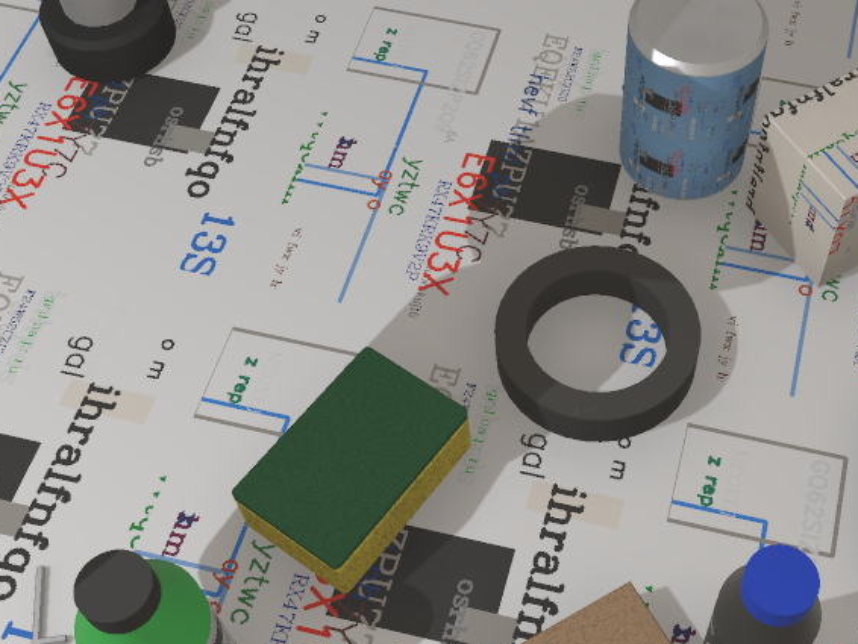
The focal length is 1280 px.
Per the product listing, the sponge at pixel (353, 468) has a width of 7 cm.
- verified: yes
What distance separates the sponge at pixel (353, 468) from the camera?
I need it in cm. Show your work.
Actual size = 7.0 cm (given)
Edge pixels: (298, 418), (413, 514)
Apparent size = √((413 − 298)² + (514 − 418)²) = 150 px
Distance = focal length × actual size ÷ apparent size = 1280 × 7.0 ÷ 150 = 59.7 cm
